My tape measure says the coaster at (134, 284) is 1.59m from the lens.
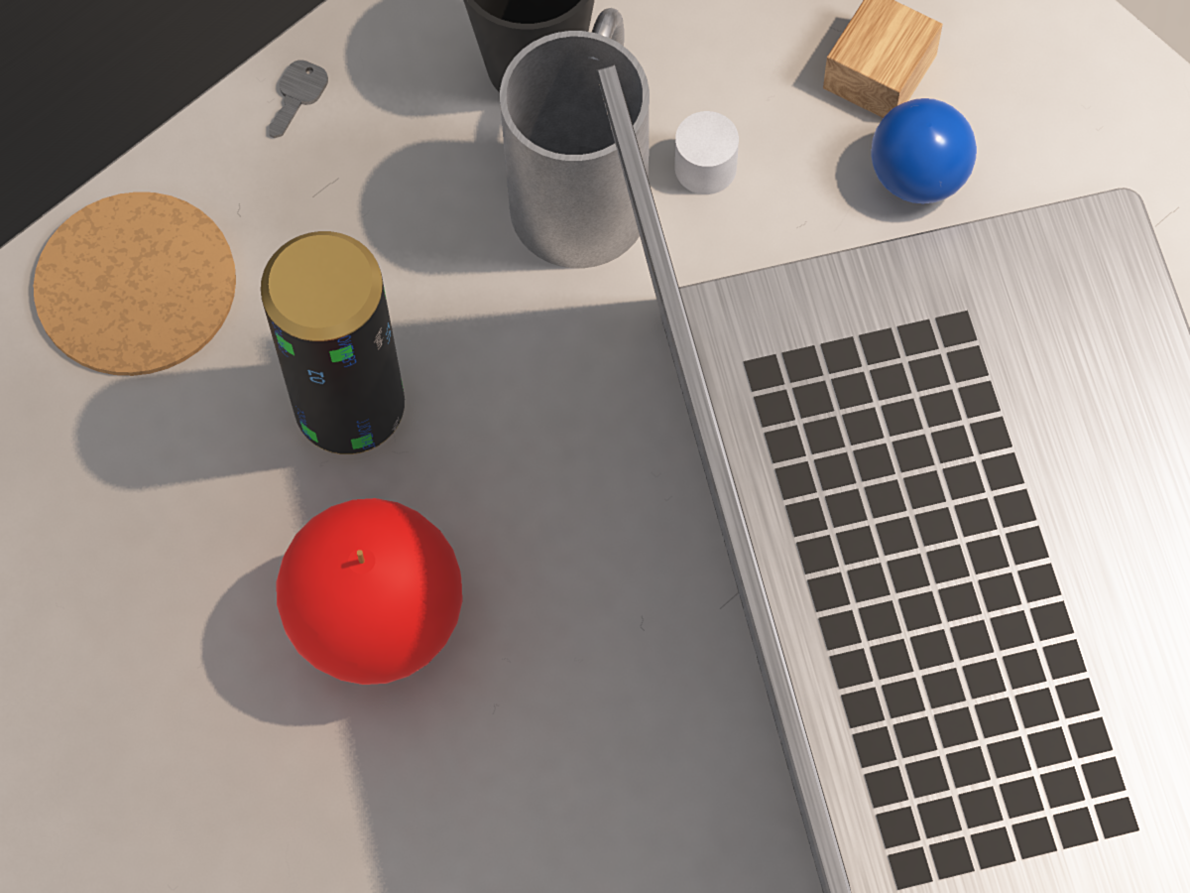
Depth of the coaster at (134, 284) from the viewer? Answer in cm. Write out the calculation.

Depth = 159.0 cm (from the question)
So the depth is 159.0 cm.
